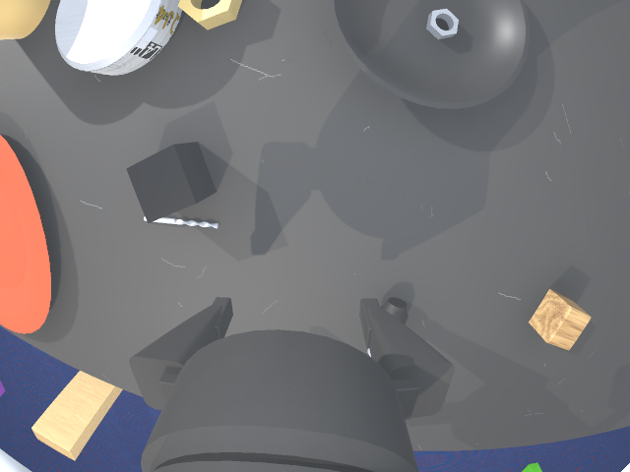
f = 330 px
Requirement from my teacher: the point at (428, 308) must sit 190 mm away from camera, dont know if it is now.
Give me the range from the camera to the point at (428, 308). about 213 mm
